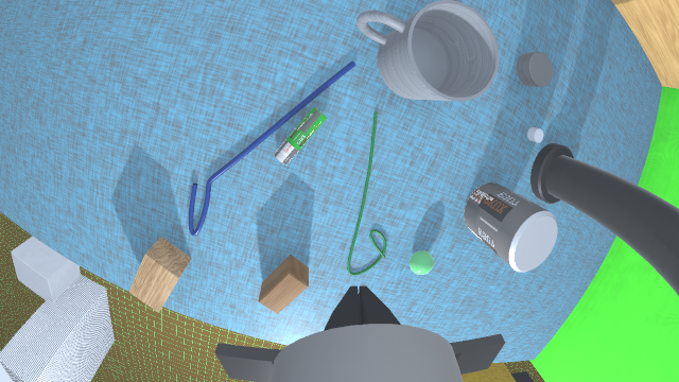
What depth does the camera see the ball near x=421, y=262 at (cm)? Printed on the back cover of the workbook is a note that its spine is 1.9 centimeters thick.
33

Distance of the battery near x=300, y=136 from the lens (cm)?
27.8

